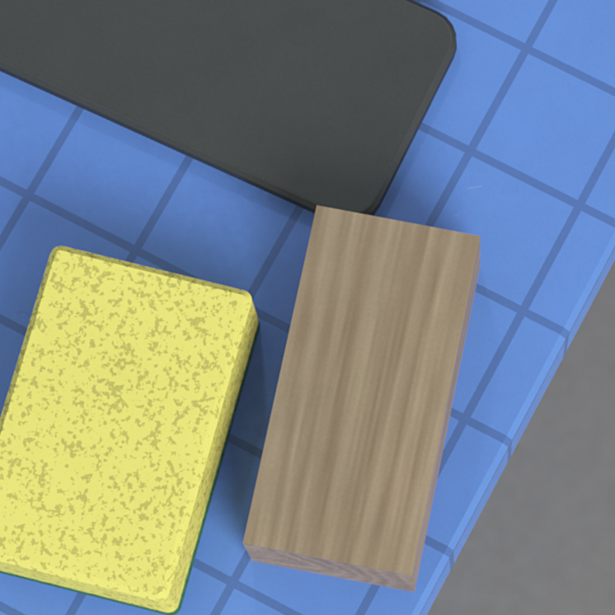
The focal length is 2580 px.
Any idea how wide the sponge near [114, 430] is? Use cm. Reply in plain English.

Width-wise, the sponge near [114, 430] comes in at 6.7 centimeters.

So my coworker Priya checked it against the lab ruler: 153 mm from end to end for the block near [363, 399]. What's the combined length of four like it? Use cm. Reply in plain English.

Going by the figure you gave, it's 61.2 centimeters.

